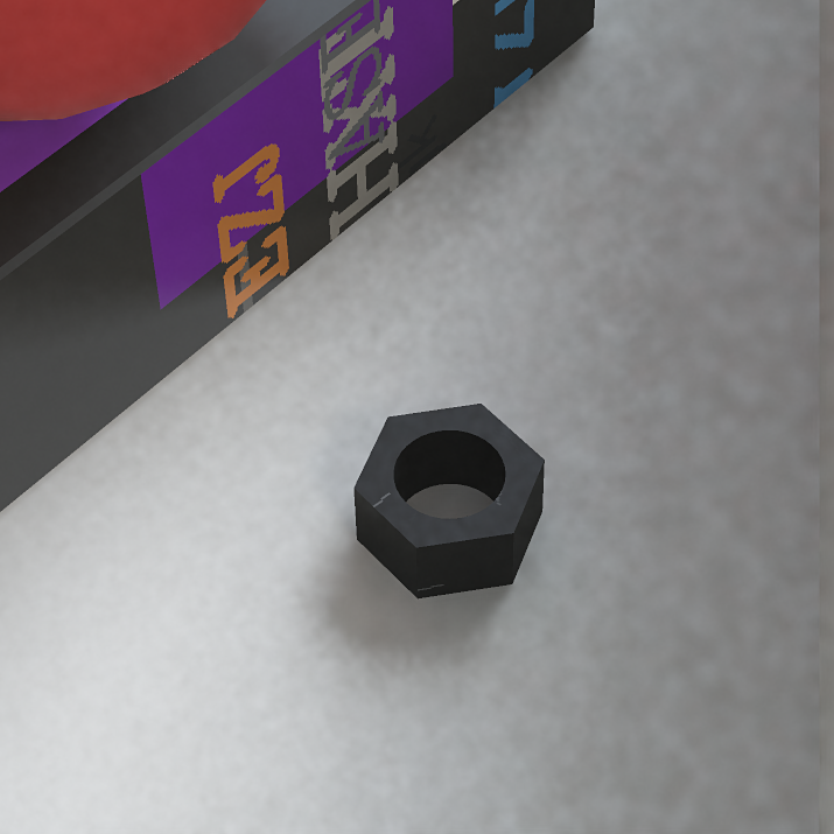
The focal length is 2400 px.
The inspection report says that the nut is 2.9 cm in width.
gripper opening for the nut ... 2.9 cm.
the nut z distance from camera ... 38 cm.
